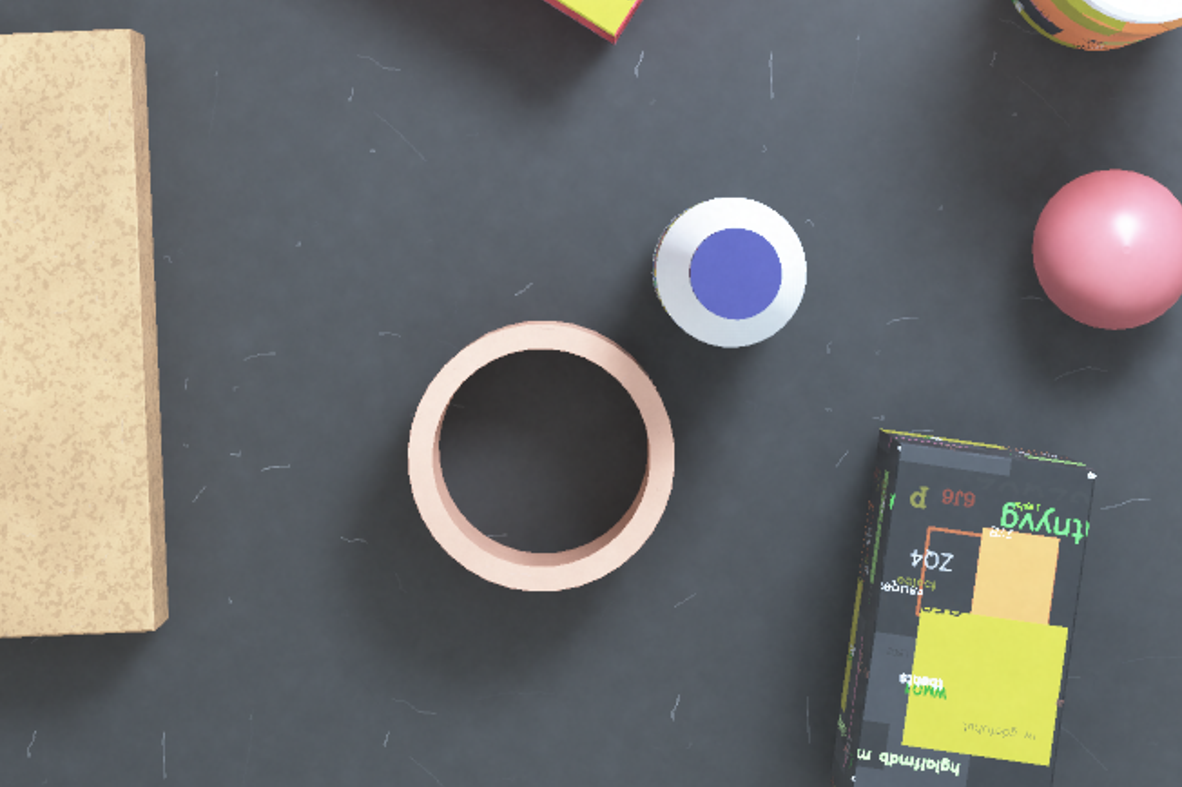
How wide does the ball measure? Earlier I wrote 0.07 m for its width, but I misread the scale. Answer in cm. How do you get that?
Distance ~ 114.2 cm
Endpoints: (1057, 193), (1170, 305)
Size in the image = sqrt((1170 - 1057)**2 + (305 - 193)**2) = 159 px
Focal length ~ 3270 px
Physical size = distance * size in the image / focal length = 114.2 * 159 / 3270 = 5.6 cm
